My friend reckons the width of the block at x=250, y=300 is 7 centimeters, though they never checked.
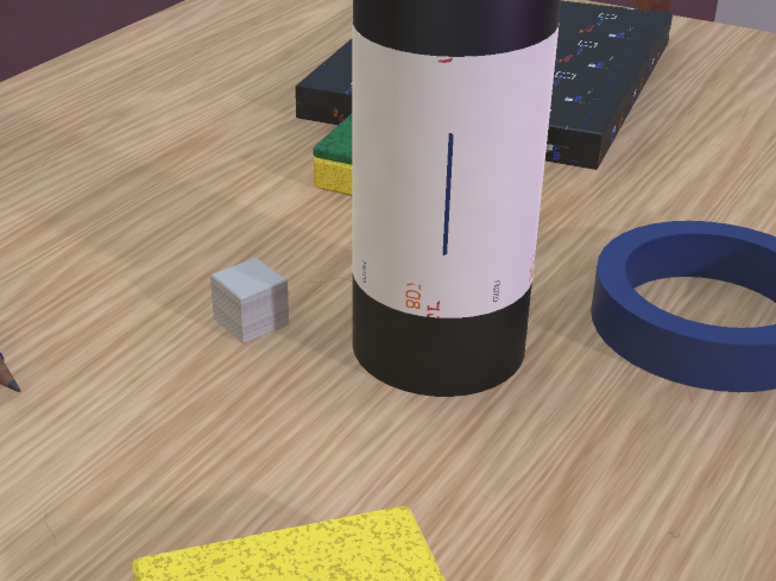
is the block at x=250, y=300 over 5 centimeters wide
No.

